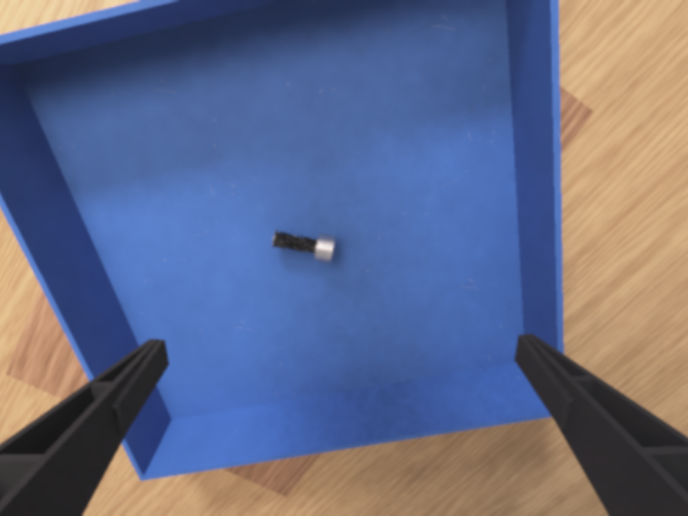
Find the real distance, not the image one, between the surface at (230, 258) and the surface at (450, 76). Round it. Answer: 15 cm.
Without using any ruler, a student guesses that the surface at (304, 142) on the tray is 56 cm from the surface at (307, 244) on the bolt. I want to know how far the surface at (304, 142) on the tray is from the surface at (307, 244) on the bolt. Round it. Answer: 5 cm.
